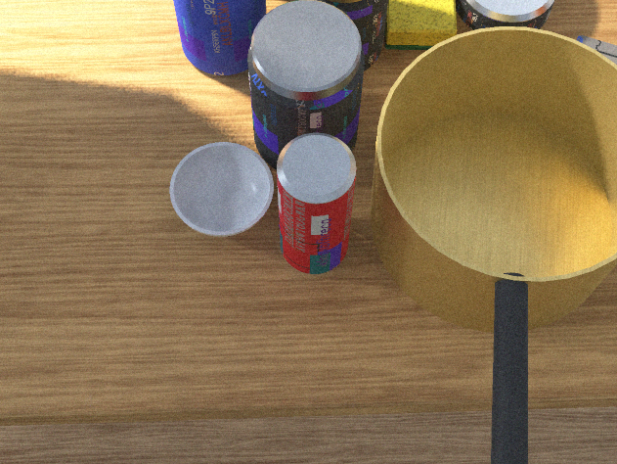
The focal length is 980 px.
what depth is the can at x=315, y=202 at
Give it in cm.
64.3 cm
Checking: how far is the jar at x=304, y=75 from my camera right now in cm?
68.3 cm
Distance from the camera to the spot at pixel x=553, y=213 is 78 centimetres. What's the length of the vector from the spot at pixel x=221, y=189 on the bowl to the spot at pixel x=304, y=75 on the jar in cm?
14.5 cm
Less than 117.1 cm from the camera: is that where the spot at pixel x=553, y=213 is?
yes
